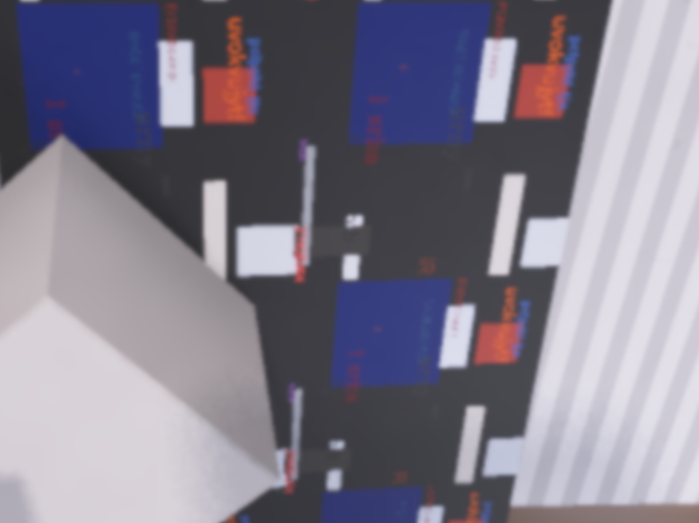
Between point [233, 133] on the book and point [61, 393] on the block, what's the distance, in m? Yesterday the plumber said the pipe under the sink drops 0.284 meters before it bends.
0.055 meters
